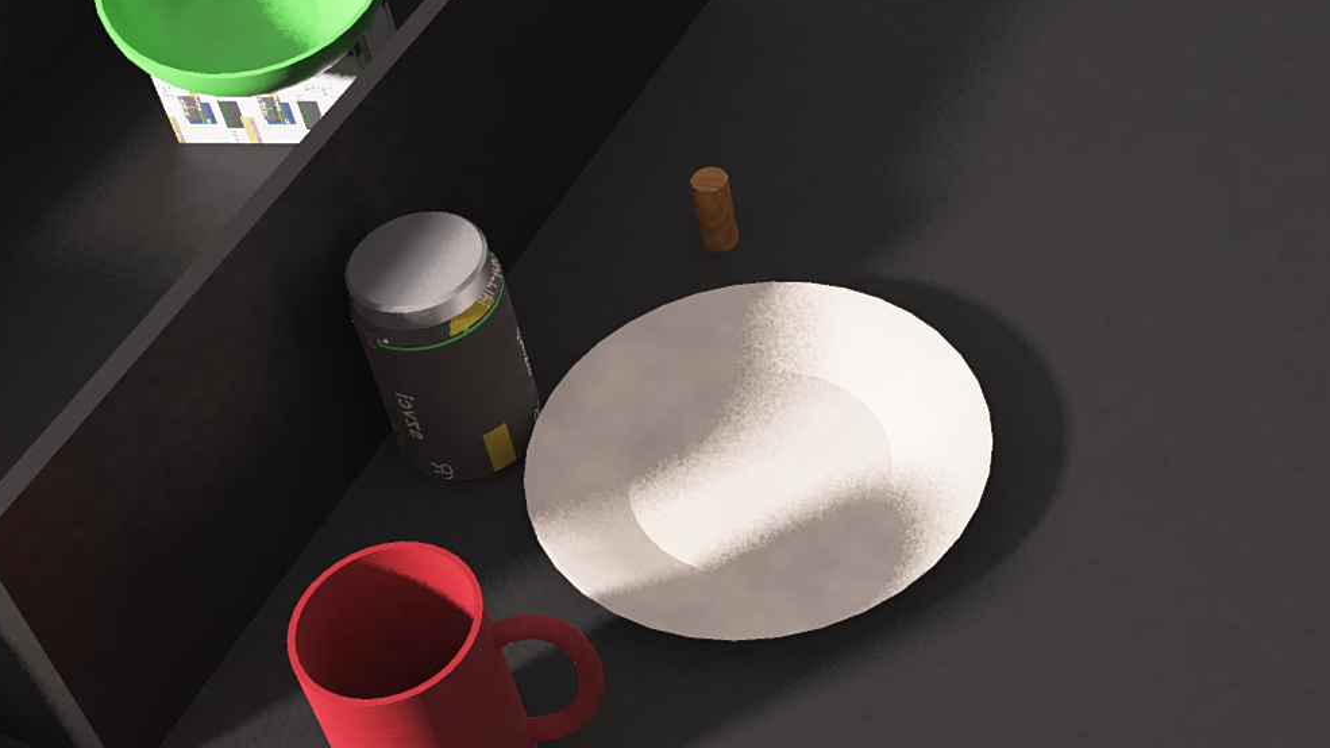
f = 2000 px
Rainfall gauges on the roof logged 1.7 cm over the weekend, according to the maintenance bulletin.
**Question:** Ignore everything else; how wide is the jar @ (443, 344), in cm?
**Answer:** 6.9 cm.

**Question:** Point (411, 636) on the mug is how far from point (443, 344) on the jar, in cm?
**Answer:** 13.7 cm.

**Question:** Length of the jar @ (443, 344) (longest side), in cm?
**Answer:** 13.1 cm.

